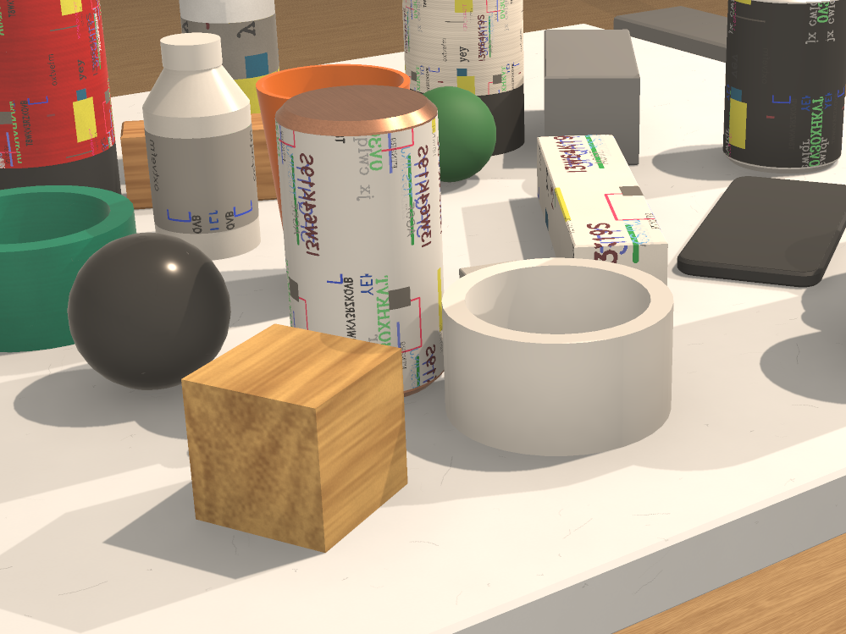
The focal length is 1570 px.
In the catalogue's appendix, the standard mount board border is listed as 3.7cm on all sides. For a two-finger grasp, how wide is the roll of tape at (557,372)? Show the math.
Distance ≈ 63.0 cm
Edge pixels: (444, 357), (671, 357)
Size in the image = 671 − 444 = 227 px
Actual size = distance × size in the image ÷ focal length = 63.0 × 227 ÷ 1570 = 9.1 cm
